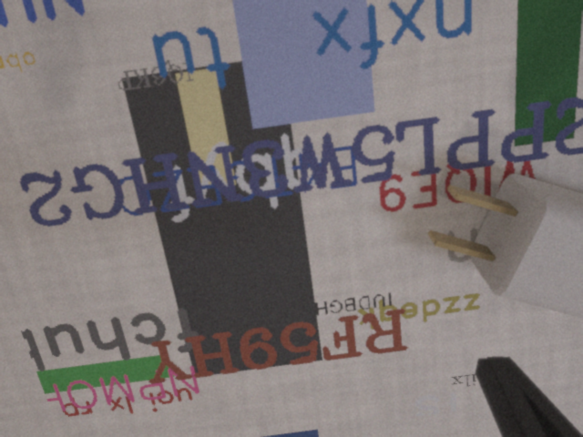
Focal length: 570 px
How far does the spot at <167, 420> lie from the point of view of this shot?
7in.

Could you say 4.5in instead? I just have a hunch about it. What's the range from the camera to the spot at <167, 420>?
7in.

